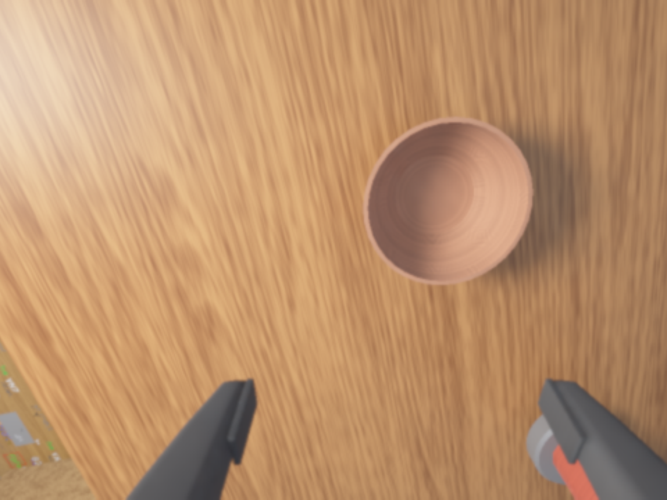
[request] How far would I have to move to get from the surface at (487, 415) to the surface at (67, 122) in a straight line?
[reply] ~17 inches
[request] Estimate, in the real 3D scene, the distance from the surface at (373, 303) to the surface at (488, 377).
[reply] Approximately 5.4 inches.
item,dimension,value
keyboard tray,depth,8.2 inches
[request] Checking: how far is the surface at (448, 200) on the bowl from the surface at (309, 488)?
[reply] I'd say 12.9 inches.
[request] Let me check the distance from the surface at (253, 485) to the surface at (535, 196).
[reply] Roughly 15.3 inches in a straight line.
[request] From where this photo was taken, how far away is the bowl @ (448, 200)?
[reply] Looks like 11.3 inches.
